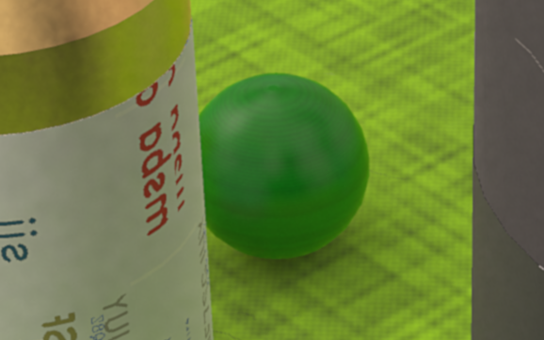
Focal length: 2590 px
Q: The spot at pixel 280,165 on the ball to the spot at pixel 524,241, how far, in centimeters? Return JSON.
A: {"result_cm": 23.4}
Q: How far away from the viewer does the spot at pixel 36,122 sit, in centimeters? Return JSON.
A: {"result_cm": 43.6}
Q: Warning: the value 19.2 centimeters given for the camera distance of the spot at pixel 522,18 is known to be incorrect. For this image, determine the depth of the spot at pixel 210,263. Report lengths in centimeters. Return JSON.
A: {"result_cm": 56.1}
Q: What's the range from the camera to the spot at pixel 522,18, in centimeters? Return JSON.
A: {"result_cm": 28.7}
